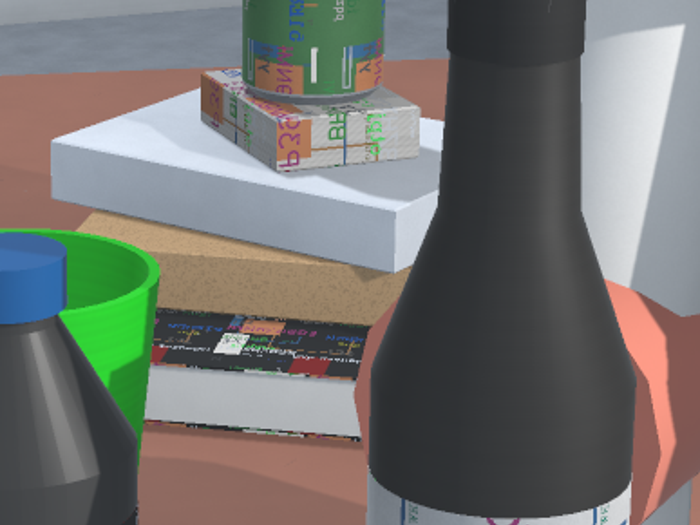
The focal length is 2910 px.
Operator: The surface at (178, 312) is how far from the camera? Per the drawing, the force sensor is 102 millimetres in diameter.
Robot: I'd say 1056 millimetres.
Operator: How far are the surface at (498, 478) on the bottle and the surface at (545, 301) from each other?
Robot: Around 40 millimetres, point to point.
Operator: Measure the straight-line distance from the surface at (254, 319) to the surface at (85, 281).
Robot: Straight line: 213 millimetres.
